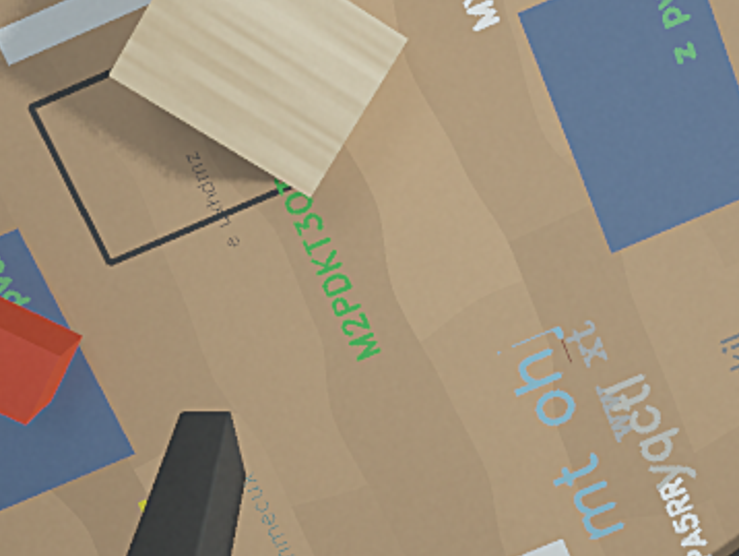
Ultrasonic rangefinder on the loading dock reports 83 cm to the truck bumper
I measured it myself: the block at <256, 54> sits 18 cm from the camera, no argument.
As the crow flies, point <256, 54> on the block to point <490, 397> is 11 cm.
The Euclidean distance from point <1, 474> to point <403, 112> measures 15 cm.
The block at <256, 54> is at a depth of 18 cm.
